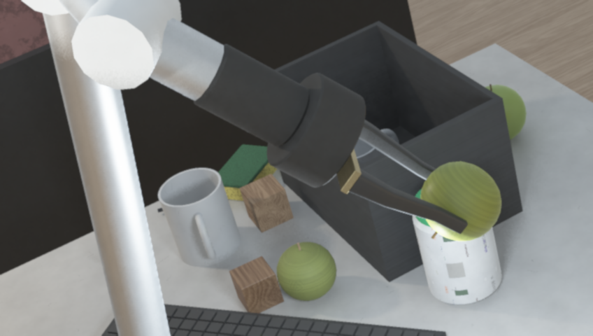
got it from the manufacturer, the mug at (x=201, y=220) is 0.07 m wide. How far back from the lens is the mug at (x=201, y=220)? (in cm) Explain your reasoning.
Actual size = 7.0 cm (given)
Edge pixels: (169, 227), (230, 207)
Apparent size = √((230 − 169)² + (227 − 207)²) = 64 px
Focal length ≈ 1270 px
Distance = focal length × actual size ÷ apparent size = 1270 × 7.0 ÷ 64 = 138.9 cm
